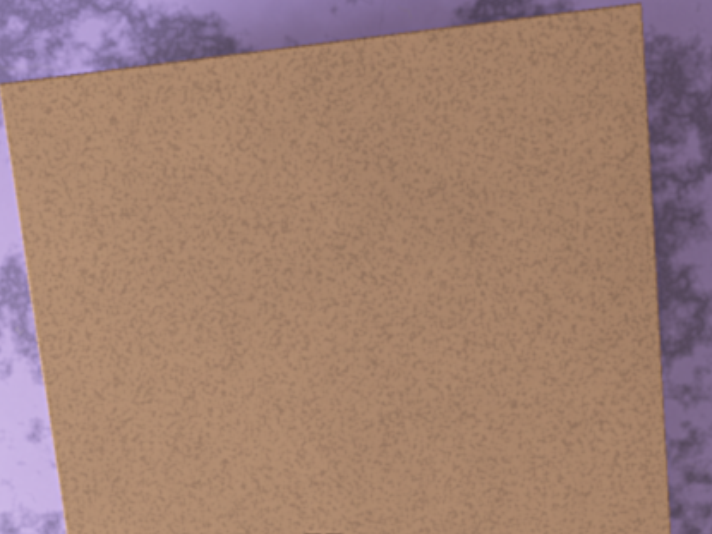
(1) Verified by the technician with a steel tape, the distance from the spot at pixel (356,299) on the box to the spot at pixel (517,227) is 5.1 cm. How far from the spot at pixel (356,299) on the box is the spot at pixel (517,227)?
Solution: The segment joining the spot at pixel (356,299) on the box and the spot at pixel (517,227) has a length of 5.1 cm.
